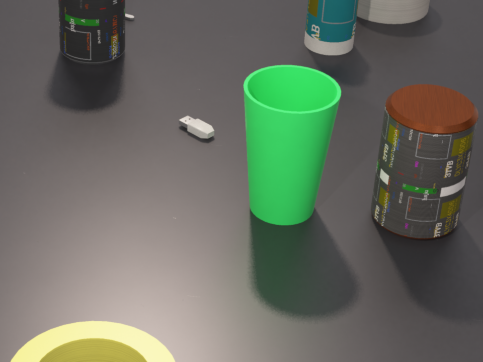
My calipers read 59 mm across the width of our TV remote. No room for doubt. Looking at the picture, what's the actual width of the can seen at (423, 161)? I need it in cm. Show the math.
Depth: about 97.9 cm
Endpoints: (378, 155), (468, 168)
Span in the image = sqrt((468 - 378)^2 + (168 - 155)^2) = 91 px
Focal length: about 1210 px
Real span = depth * span in the image / focal length = 97.9 * 91 / 1210 = 7.4 cm
